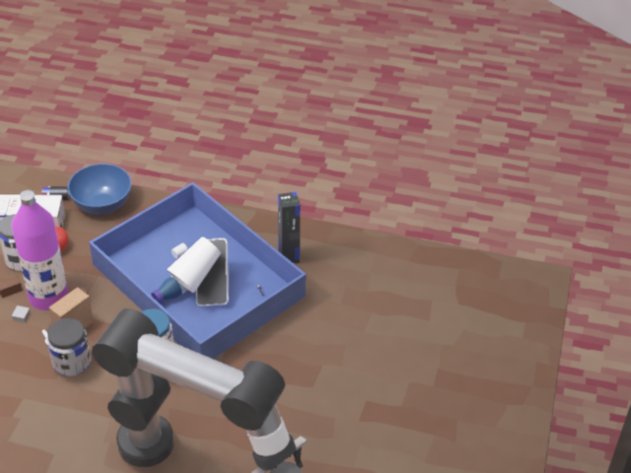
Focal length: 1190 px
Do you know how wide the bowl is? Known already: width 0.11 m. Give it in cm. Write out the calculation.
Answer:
Physical span = 11.0 cm (from the question)
There's nothing to calculate: the width is 11.0 cm.
